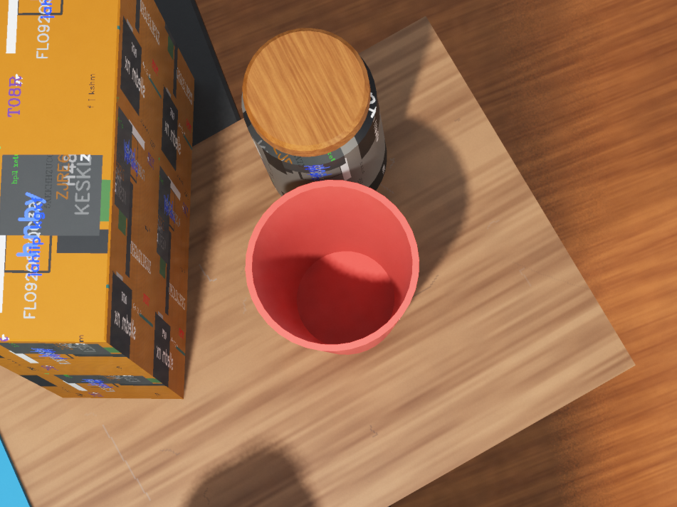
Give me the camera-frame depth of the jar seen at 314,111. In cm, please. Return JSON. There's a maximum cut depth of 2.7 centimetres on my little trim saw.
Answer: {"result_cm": 84}
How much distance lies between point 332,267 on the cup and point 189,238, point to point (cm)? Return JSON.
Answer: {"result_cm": 7.5}
